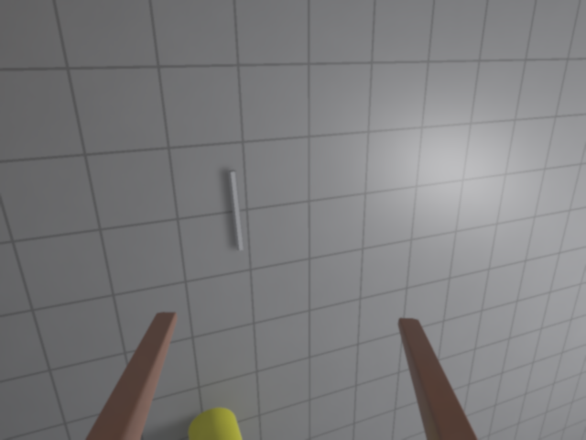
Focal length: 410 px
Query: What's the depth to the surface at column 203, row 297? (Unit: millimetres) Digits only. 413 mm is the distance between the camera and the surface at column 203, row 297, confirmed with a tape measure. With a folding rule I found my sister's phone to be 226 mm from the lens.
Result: 413
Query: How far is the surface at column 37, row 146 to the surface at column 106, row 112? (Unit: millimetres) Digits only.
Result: 58
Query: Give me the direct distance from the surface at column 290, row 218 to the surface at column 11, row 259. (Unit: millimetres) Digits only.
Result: 247
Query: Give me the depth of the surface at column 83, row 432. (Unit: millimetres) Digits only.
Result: 416
